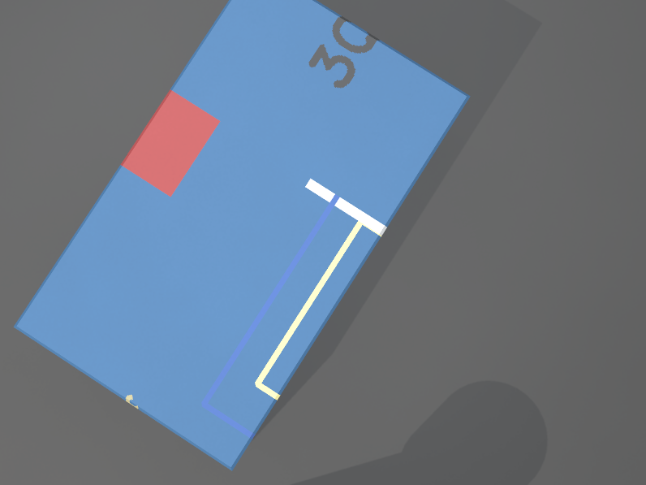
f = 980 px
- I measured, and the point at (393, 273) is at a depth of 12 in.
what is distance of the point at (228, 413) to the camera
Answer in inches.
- Along the camera's viewing axis, the point at (228, 413) is 10.2 in out.
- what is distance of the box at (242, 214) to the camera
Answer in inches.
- The distance from the camera to the box at (242, 214) is 10.4 in.
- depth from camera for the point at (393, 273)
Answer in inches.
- The camera is separated from the point at (393, 273) by 12 in.
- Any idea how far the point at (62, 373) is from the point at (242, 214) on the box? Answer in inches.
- The distance from the point at (242, 214) on the box to the point at (62, 373) is 3.4 in.
